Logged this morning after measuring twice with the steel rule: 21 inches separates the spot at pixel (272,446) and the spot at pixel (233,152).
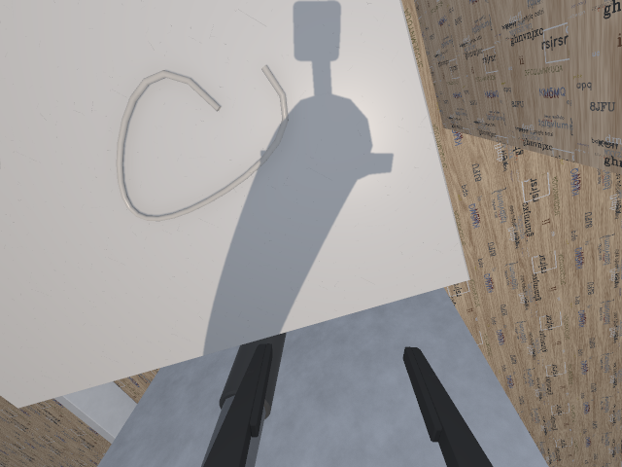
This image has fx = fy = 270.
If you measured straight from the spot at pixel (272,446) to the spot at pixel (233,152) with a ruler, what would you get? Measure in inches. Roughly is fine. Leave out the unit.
21
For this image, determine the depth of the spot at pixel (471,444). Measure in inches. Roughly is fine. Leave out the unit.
3
